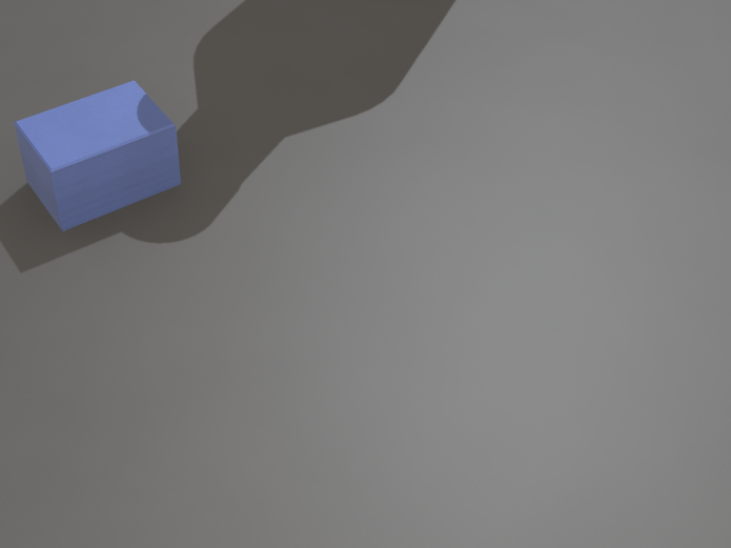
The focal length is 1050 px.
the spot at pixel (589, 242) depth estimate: 37 cm
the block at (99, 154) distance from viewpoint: 35 cm
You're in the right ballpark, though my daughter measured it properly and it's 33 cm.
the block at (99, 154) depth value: 33 cm
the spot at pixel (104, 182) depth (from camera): 34 cm
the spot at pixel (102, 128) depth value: 34 cm
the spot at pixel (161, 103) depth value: 39 cm
